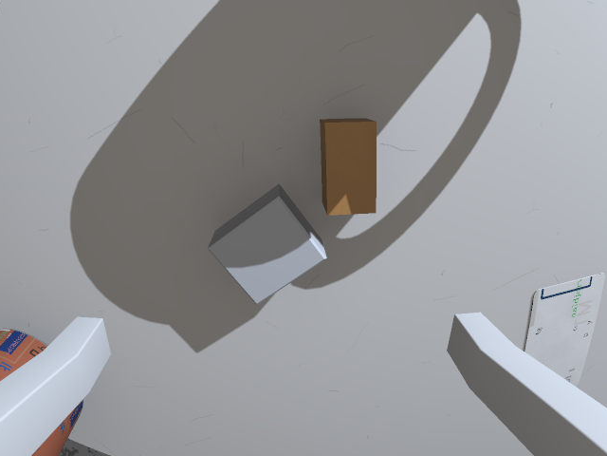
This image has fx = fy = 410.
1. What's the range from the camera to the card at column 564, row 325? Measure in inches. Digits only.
8
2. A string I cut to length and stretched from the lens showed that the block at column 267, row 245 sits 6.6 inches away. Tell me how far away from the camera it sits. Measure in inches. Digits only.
6.6
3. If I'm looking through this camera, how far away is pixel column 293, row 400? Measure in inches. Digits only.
8.9
